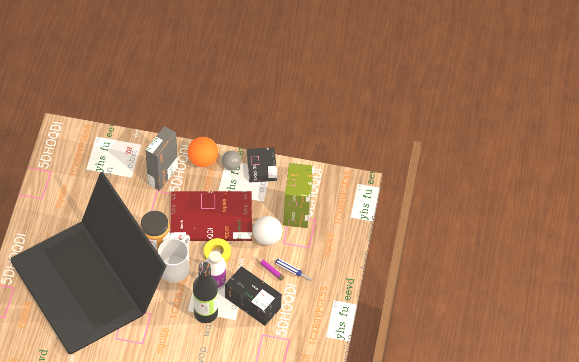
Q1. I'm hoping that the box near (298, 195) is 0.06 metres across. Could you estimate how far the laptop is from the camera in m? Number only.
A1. 4.3

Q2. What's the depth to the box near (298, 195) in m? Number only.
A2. 4.27

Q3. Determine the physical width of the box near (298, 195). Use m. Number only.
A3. 0.07

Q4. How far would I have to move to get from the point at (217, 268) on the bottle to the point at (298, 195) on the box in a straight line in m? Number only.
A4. 0.27

